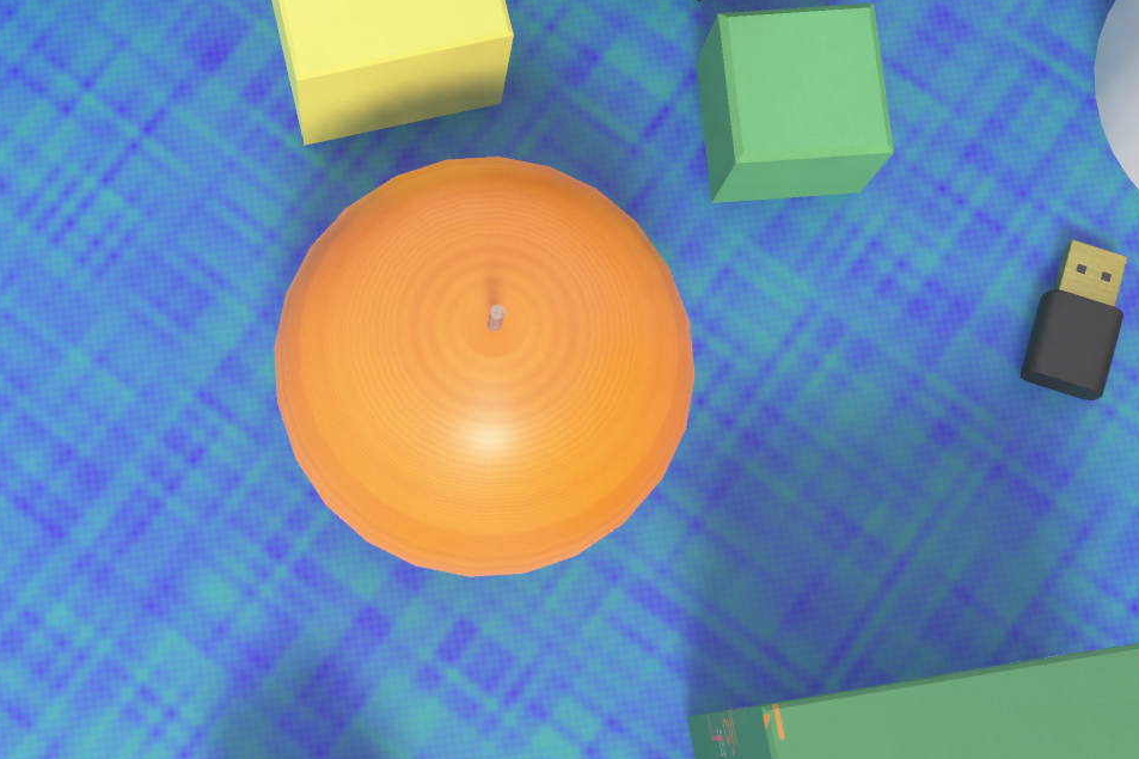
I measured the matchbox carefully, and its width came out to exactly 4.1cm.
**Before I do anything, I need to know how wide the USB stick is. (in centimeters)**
I'd put it at 1.7cm.

